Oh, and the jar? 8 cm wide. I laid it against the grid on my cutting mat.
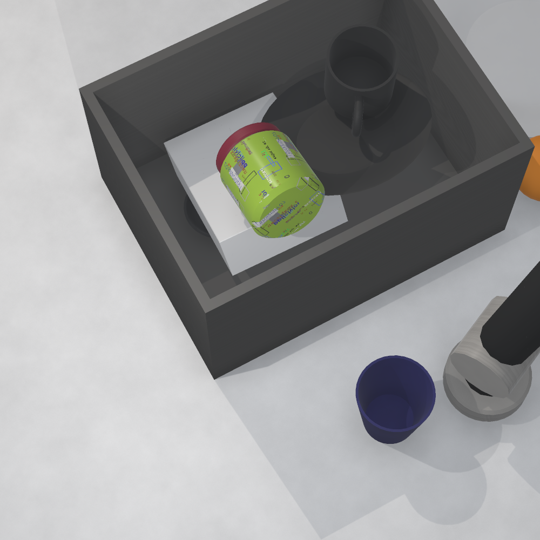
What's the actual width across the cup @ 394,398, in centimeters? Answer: around 9 cm
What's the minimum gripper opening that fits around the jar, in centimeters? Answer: 8 cm
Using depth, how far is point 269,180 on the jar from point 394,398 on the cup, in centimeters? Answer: around 30 cm
